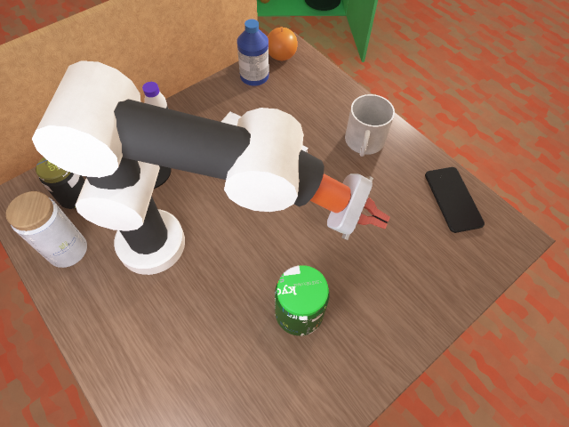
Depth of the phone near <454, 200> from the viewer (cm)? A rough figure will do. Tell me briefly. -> About 86 centimeters.
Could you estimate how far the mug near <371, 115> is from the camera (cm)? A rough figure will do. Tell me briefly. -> About 94 centimeters.
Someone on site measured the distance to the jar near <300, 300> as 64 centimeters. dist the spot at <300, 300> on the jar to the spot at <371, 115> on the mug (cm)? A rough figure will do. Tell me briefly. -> It comes to 49 centimeters.
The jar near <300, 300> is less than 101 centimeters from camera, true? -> yes
